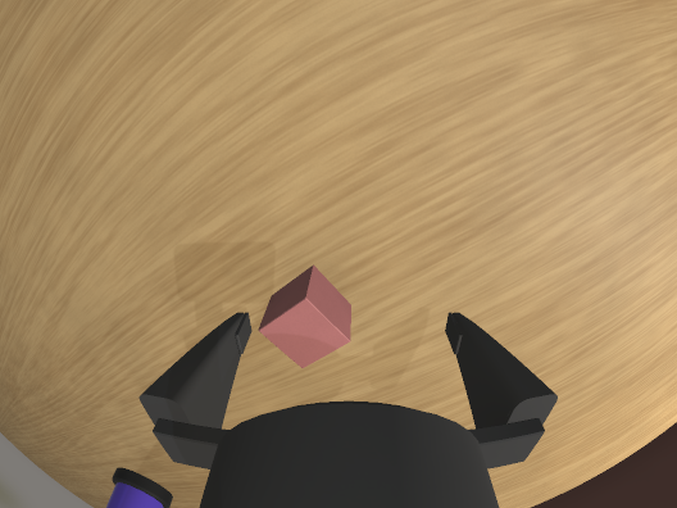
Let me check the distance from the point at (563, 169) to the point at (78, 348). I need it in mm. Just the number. 339
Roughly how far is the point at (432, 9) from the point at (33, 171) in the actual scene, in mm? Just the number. 229
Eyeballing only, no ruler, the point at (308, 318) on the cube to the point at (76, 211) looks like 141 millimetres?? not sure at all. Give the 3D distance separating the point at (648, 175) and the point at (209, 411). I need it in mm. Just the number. 235
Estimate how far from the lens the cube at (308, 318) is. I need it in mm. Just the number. 127
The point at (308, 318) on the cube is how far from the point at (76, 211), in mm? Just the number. 148
